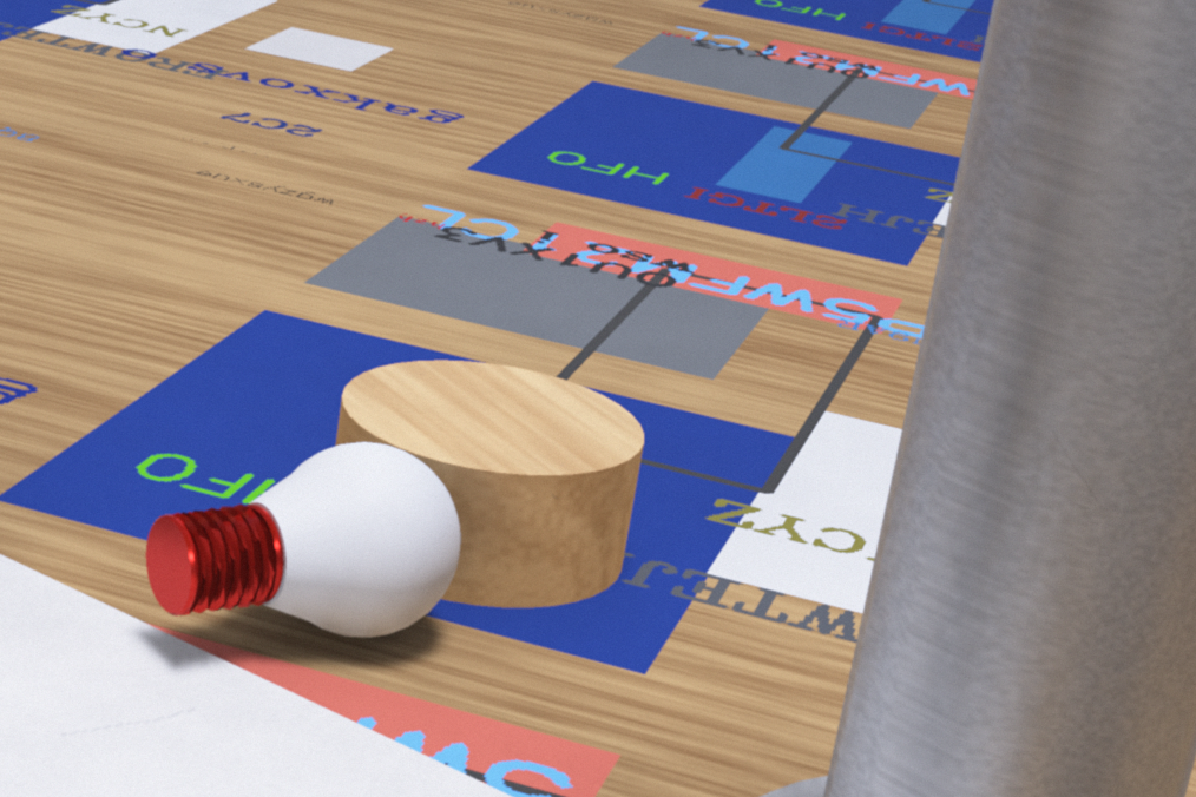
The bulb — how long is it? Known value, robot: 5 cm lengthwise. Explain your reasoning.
Real span = 5.0 cm (from the question)
No estimate is needed, so the answer is 5.0 cm.
